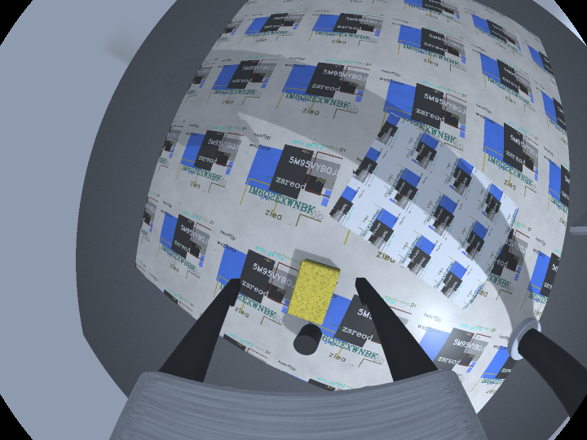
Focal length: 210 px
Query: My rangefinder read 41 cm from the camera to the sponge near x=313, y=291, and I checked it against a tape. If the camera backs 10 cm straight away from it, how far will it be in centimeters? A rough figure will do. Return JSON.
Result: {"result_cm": 51}
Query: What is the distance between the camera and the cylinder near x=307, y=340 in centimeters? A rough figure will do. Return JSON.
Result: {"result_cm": 39}
